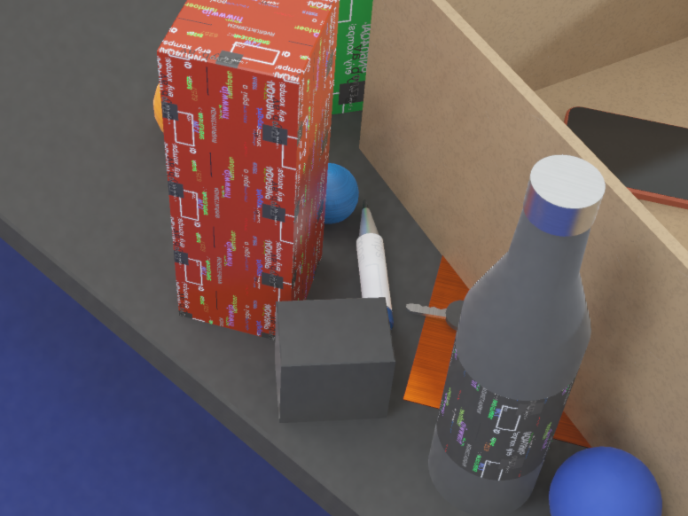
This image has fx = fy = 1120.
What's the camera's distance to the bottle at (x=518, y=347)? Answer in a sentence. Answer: The bottle at (x=518, y=347) is at a depth of 505 millimetres.
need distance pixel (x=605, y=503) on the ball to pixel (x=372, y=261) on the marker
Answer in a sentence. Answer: Measured point to point, pixel (x=605, y=503) on the ball and pixel (x=372, y=261) on the marker are 213 millimetres apart.
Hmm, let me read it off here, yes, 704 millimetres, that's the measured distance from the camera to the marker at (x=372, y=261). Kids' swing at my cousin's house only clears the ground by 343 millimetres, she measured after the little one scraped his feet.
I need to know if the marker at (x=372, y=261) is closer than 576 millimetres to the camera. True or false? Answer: false
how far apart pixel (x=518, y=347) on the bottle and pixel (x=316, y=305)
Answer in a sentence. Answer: Pixel (x=518, y=347) on the bottle and pixel (x=316, y=305) are 154 millimetres apart.
